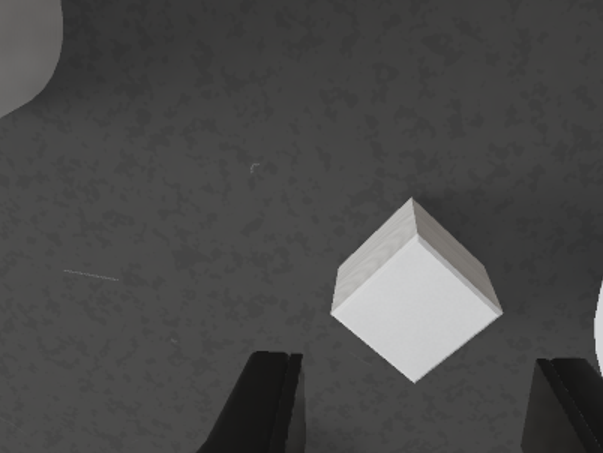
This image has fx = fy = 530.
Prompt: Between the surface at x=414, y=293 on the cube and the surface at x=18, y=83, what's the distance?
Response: approx. 4.4 in

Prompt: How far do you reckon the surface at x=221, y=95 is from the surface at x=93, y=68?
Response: approx. 1.5 in

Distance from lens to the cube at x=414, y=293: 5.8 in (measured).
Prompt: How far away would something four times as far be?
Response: 23.2 in

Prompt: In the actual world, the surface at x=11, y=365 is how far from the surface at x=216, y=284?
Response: approx. 3.9 in

